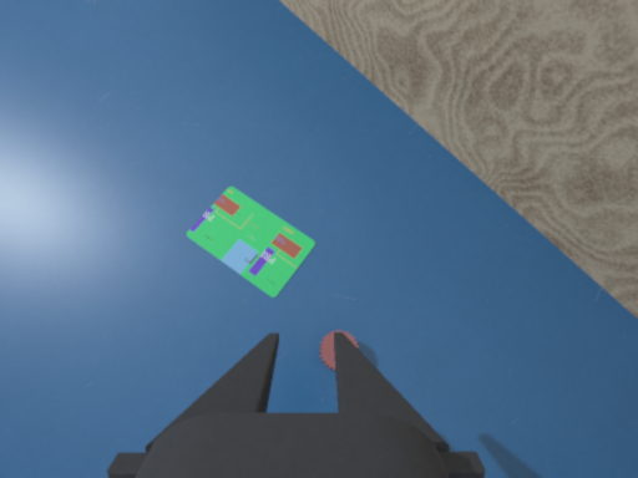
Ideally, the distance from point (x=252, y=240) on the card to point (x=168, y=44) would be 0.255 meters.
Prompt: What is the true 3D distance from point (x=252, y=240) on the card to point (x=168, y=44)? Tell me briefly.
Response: Between point (x=252, y=240) on the card and point (x=168, y=44), the distance is 0.227 meters.

